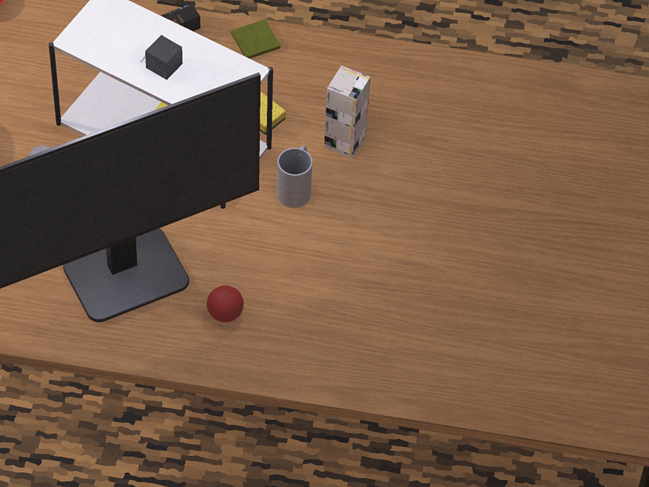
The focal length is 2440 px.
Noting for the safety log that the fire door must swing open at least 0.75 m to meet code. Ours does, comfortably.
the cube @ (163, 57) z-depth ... 4.85 m
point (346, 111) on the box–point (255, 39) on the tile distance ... 0.39 m
